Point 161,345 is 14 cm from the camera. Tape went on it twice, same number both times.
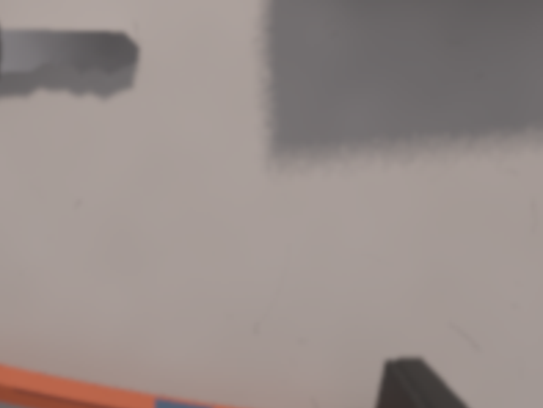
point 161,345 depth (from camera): 14 cm
